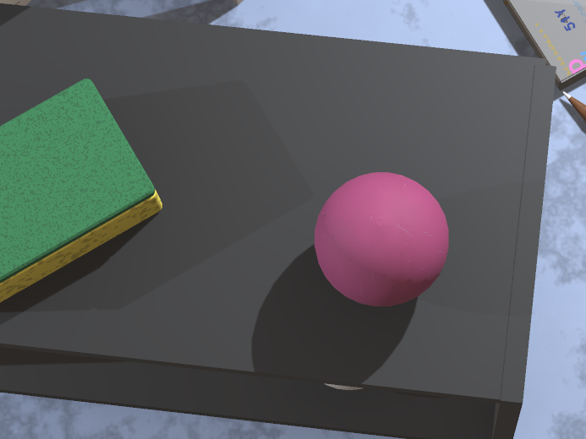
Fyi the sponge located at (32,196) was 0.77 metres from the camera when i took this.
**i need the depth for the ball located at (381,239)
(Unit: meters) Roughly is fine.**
0.73 metres

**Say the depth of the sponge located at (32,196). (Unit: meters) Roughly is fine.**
0.77 metres

